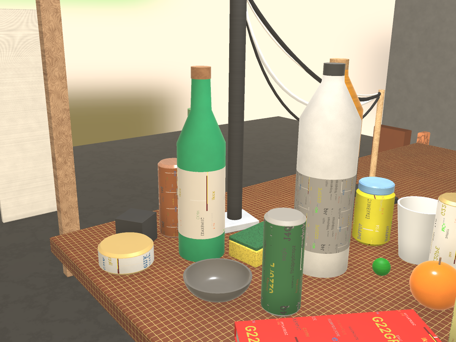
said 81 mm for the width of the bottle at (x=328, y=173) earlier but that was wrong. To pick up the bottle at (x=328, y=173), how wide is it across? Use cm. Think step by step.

Distance from the camera ≈ 67.9 cm
Opposite edges: (296, 166), (356, 172)
Apparent span = sqrt((356 - 296)^2 + (172 - 166)^2) = 60 px
Focal length ≈ 470 px
Real span = distance from the camera * apparent span / focal length = 67.9 * 60 / 470 = 8.7 cm
